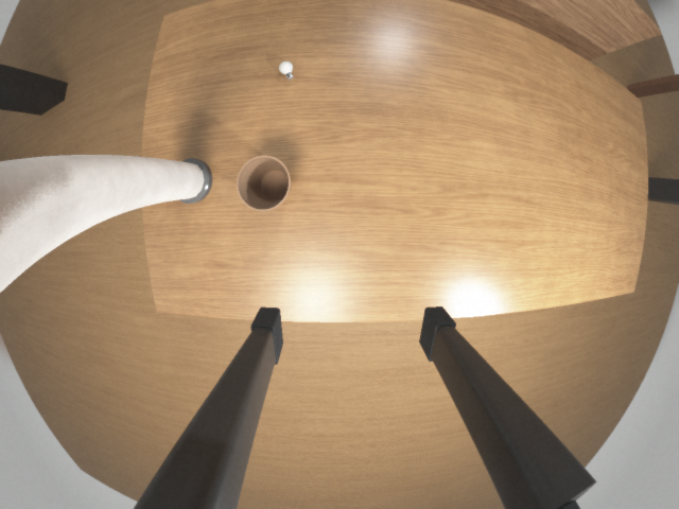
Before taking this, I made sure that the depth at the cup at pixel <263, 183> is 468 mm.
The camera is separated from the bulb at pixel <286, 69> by 402 mm.
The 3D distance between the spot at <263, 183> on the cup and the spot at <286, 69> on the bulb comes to 225 mm.
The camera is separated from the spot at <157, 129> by 435 mm.
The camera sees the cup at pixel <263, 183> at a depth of 468 mm.
